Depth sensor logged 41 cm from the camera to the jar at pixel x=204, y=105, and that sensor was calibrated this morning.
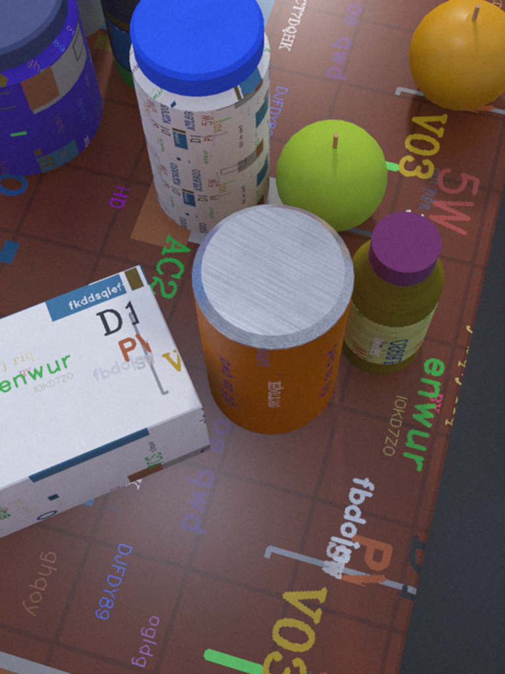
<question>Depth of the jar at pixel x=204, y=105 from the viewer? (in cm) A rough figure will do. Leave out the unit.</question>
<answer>41</answer>
